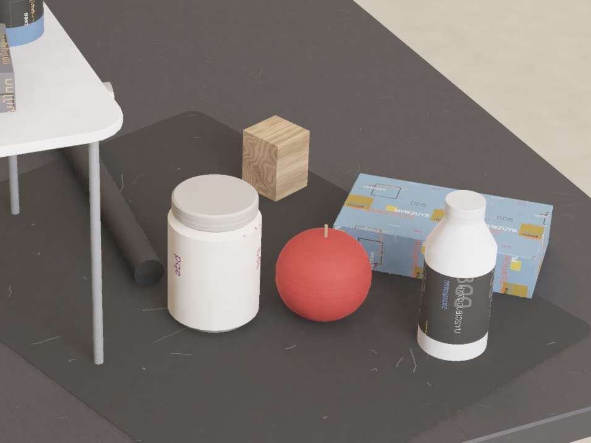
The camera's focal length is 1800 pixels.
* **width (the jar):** 0.07 m.
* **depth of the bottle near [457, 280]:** 1.33 m.
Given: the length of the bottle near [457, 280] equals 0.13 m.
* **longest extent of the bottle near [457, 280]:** 0.13 m.
